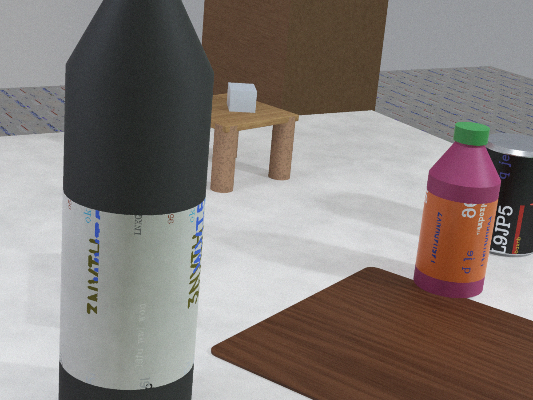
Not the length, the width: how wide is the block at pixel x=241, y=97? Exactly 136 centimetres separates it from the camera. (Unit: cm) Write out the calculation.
Depth = 136.0 cm (as stated)
Endpoints: (227, 96), (255, 98)
Size in the image = √((255 - 227)² + (98 - 96)²) = 28 px
Focal length ≈ 1010 px
Actual size = depth · size in the image / focal length = 136.0 · 28 / 1010 = 3.8 cm
